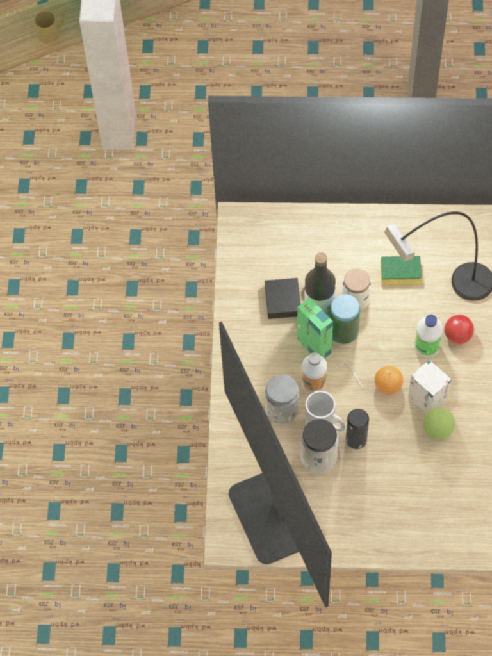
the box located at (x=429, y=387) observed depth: 4.11 metres
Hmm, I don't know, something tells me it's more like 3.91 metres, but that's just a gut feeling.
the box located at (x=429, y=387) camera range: 4.11 metres
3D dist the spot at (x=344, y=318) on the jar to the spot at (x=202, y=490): 1.11 metres
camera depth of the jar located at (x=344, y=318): 4.19 metres
